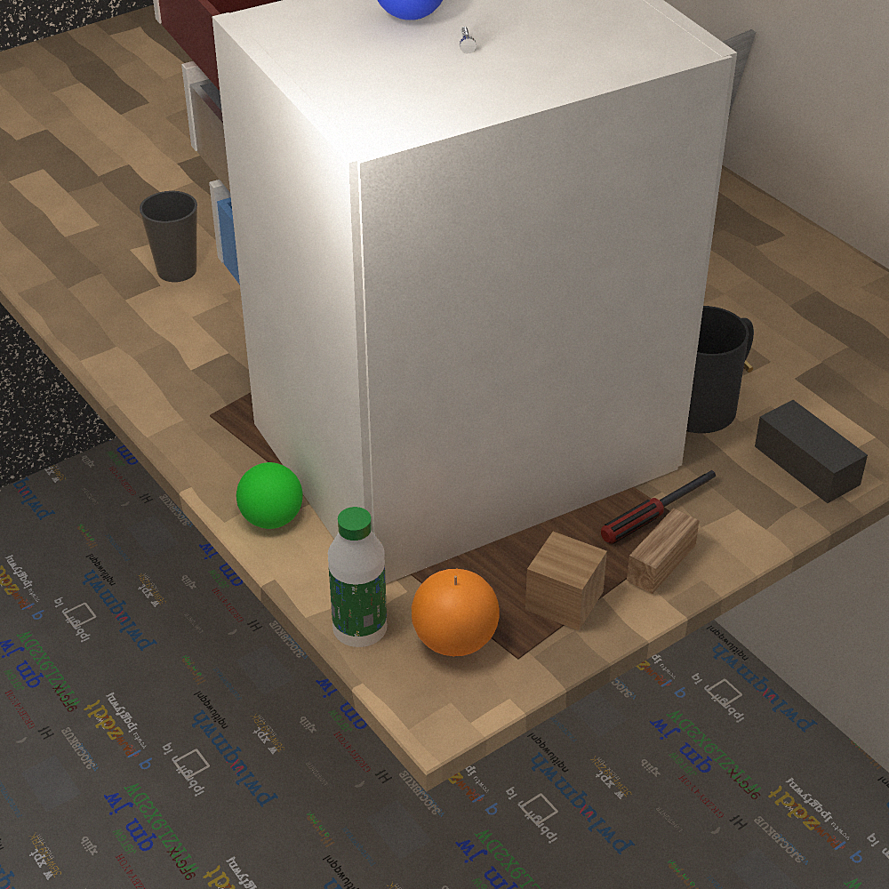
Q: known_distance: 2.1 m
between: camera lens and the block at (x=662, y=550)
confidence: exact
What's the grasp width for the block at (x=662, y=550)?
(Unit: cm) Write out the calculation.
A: Depth ≈ 210.0 cm, as given
Edges: (647, 536), (677, 564)
Apparent span = √((677 - 647)² + (564 - 536)²) = 41 px
Focal length ≈ 1610 px
Physical span = depth · apparent span / focal length = 210.0 · 41 / 1610 = 5.3 cm
